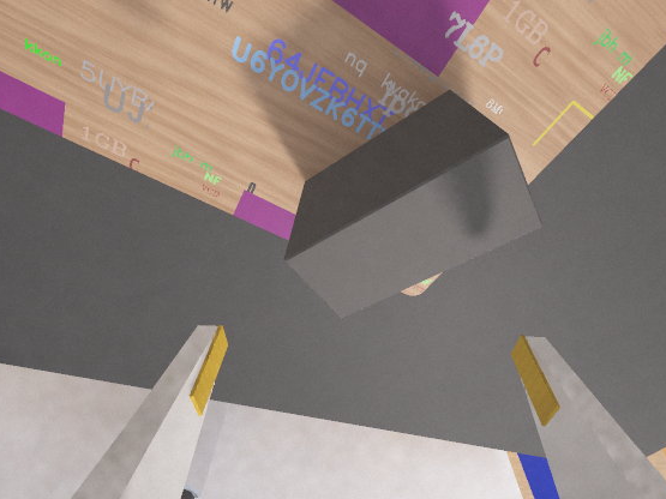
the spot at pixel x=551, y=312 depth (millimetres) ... 263
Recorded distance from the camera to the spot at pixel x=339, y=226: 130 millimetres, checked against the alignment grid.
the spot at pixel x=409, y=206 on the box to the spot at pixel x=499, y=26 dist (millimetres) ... 107
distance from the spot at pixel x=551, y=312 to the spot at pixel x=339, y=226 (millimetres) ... 228
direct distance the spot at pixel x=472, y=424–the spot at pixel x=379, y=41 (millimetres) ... 391
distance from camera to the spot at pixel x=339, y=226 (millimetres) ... 130
